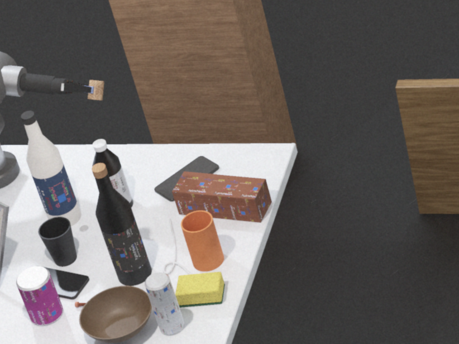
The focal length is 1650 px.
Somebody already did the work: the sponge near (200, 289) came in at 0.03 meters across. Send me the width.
0.03 meters

